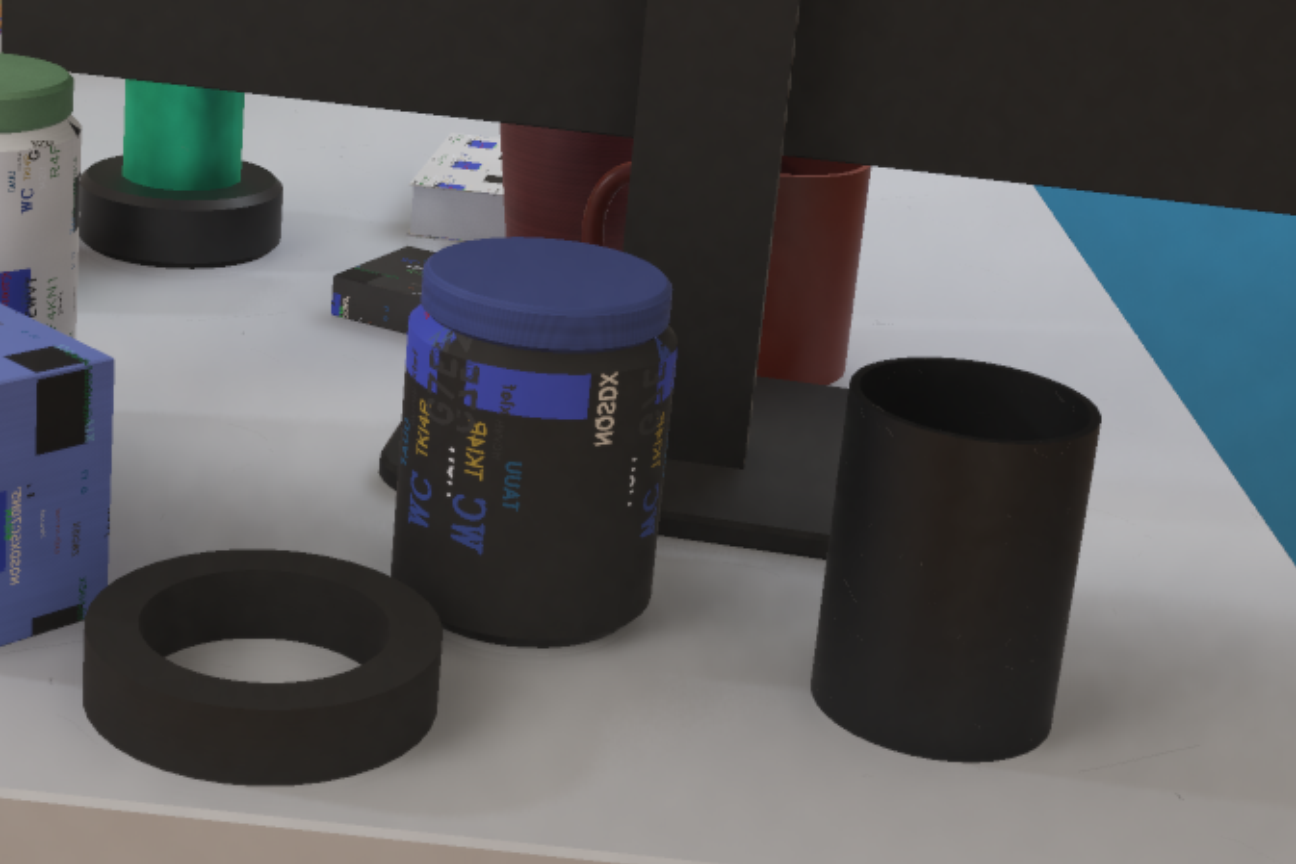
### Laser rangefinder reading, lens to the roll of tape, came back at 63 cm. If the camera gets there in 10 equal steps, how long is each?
6.3 cm

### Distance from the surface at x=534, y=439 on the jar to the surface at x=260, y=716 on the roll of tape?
13.2 cm

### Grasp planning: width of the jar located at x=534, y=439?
8.8 cm

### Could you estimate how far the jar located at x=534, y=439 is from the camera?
70.7 cm

